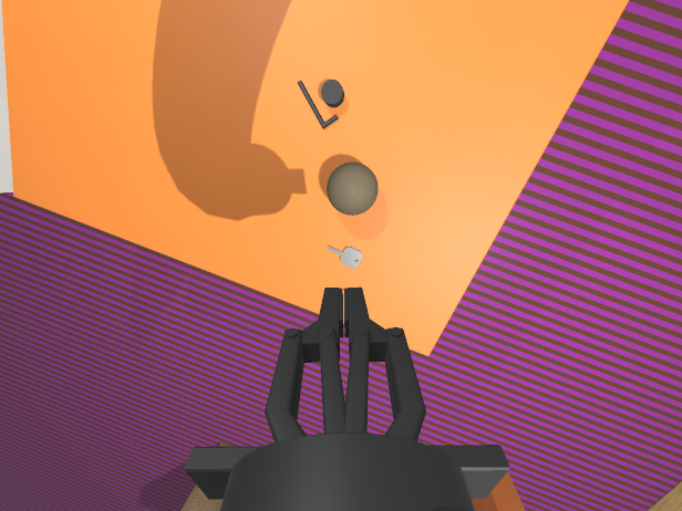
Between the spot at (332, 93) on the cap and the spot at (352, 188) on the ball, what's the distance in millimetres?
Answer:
approx. 107 mm
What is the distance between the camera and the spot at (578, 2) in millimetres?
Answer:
approx. 250 mm
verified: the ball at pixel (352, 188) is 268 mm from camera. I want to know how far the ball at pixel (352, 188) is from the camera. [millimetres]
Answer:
268 mm
